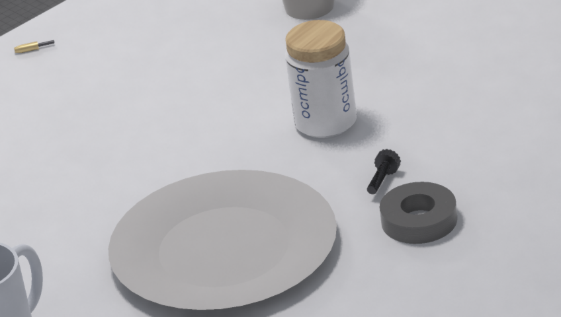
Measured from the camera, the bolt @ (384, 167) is 2.06 m away.
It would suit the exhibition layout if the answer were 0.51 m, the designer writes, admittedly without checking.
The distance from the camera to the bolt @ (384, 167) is 2.06 m.
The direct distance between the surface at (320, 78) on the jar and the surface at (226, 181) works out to 0.13 m.
